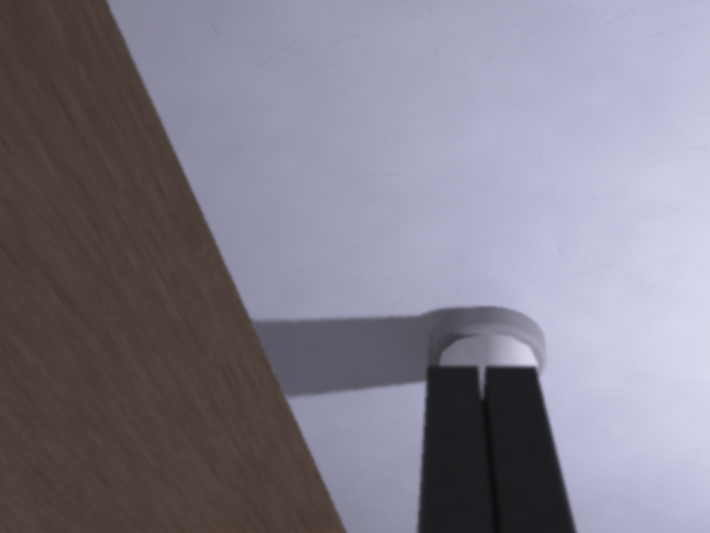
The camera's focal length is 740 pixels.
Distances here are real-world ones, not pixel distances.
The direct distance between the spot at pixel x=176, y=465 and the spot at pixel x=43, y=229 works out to 102.2 centimeters.
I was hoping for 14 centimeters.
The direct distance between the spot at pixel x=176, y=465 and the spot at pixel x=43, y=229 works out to 102.2 centimeters.
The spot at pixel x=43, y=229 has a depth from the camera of 176.9 centimeters.
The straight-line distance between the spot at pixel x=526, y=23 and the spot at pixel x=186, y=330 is 170.6 centimeters.
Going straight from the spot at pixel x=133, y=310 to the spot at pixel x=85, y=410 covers 52.5 centimeters.
